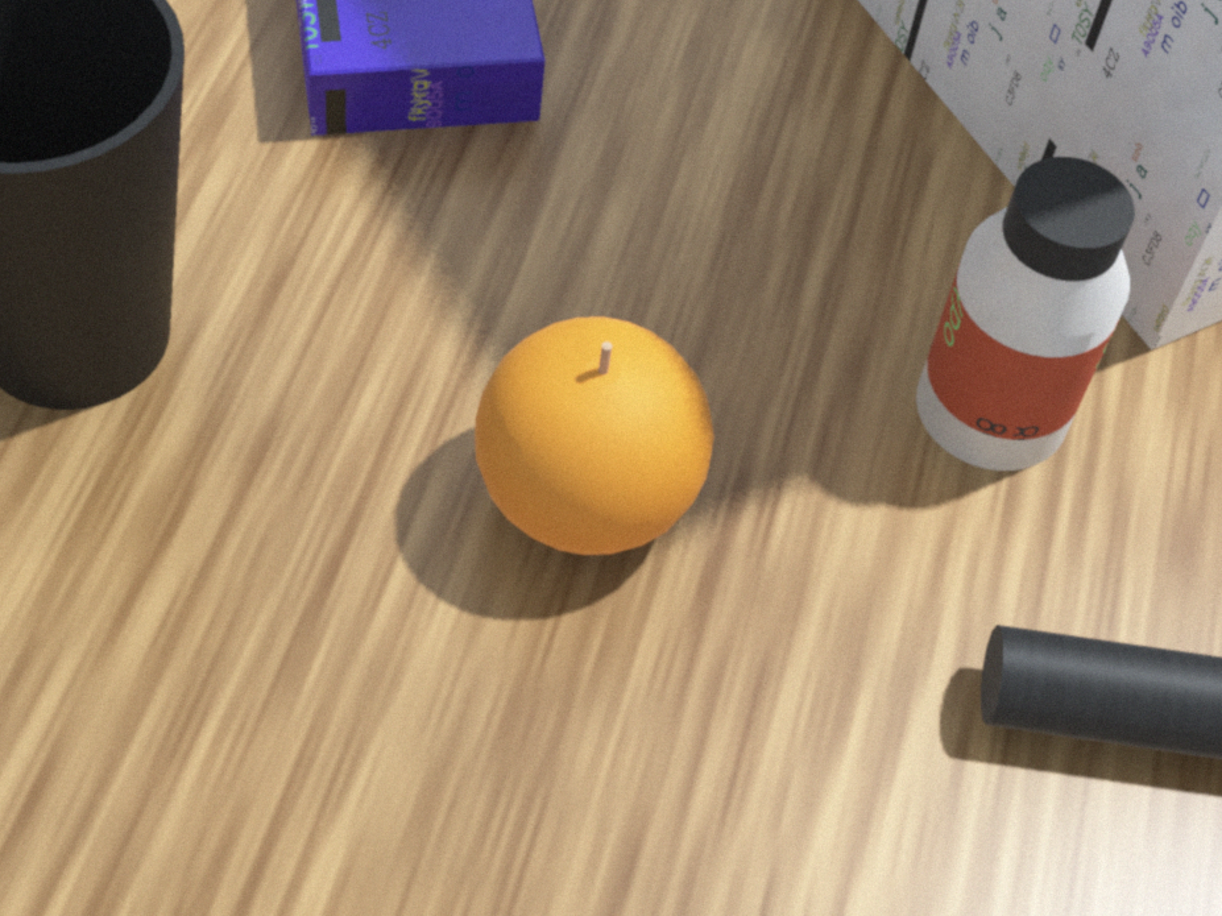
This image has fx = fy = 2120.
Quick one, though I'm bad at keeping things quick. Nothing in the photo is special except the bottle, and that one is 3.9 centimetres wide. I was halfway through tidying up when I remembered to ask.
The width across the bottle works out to 3.9 centimetres.
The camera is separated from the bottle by 49.9 centimetres.
